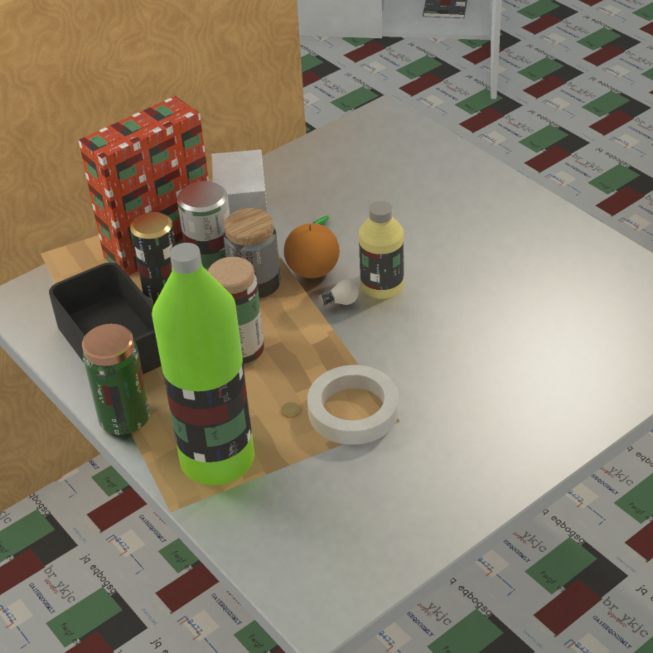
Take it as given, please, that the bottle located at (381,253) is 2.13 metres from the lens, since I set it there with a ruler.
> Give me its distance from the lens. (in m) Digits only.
2.13
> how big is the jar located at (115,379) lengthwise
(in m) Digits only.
0.18
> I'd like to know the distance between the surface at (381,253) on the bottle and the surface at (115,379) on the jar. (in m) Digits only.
0.51
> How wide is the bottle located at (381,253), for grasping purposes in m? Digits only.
0.07
